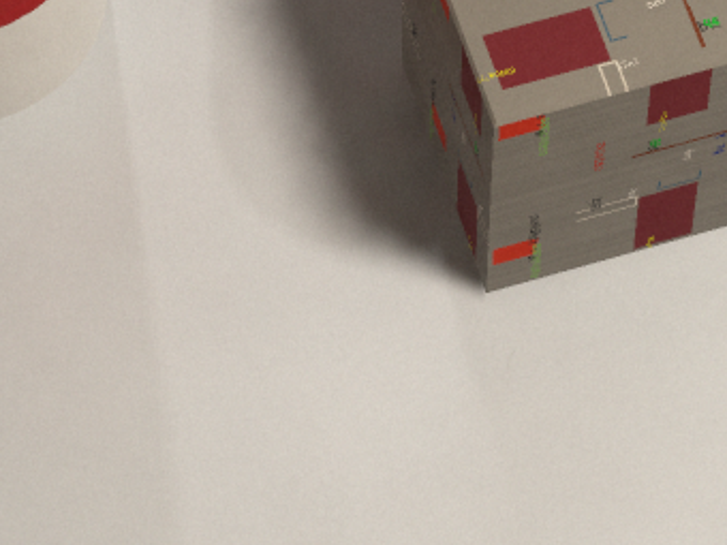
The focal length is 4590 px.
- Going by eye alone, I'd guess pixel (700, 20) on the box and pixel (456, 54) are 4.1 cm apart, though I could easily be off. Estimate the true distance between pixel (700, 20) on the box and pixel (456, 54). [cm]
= 5.4
